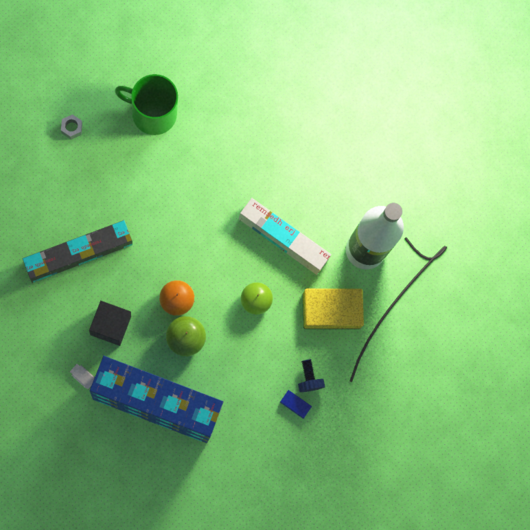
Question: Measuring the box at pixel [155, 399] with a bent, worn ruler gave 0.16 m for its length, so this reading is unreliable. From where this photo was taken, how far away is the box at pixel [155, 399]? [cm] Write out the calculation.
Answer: Real size ≈ 22.5 cm
Opposite edges: (94, 376), (216, 422)
Size in the image = √((216 - 94)² + (422 - 376)²) = 130 px
Focal length ≈ 1350 px
Distance = focal length · real size / size in the image = 1350 · 22.5 / 130 = 233.7 cm
